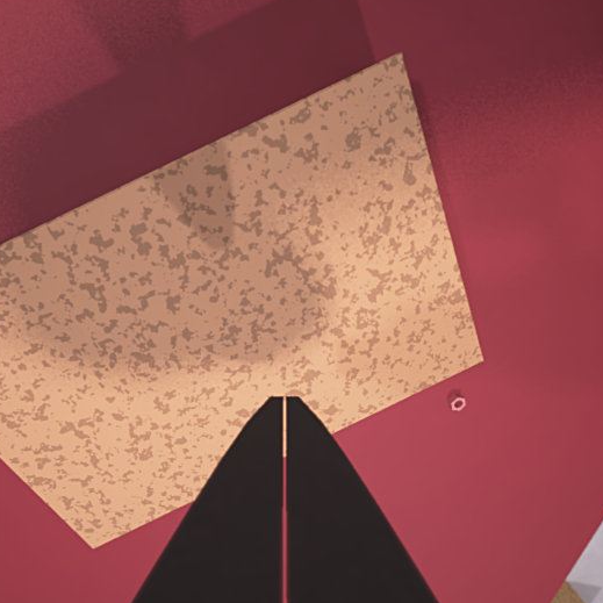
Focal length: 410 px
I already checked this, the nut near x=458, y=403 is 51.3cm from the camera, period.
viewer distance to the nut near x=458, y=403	51.3cm
